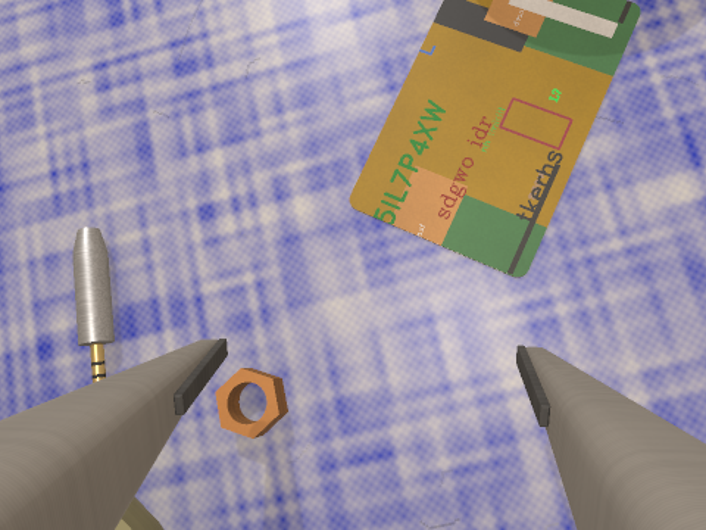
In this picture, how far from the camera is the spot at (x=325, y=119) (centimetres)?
17.2
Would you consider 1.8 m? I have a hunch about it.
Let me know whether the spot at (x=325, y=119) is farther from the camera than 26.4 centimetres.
no
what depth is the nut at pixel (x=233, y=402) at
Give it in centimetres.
15.8
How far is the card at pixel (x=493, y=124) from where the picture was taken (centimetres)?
16.1
